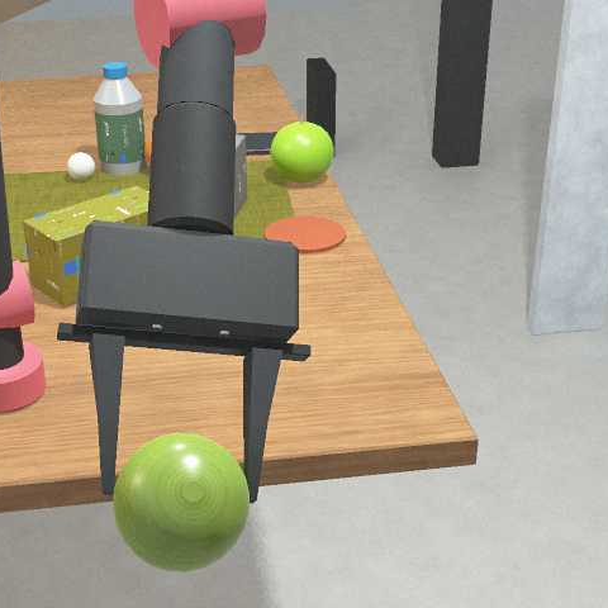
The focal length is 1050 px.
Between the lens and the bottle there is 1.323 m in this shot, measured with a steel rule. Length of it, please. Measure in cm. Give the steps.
Distance from the camera = 132.3 cm (given)
Opposite edges: (114, 62), (124, 174)
Size in the image = √((124 − 114)² + (174 − 62)²) = 112 px
Physical size = distance from the camera × size in the image ÷ focal length = 132.3 × 112 ÷ 1050 = 14.1 cm
